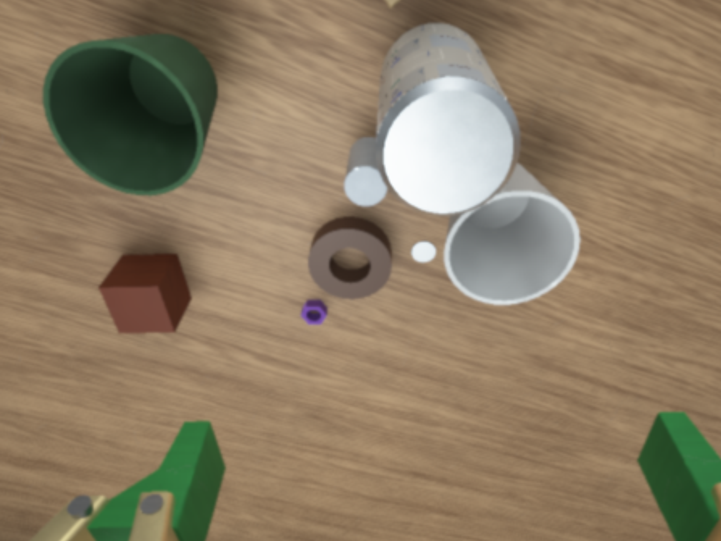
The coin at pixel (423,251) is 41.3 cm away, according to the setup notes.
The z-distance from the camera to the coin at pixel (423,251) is 41.3 cm.
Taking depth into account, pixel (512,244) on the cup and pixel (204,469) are 30.1 cm apart.
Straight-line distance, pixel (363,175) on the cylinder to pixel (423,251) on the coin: 10.5 cm.
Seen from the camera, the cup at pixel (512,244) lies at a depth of 37.8 cm.
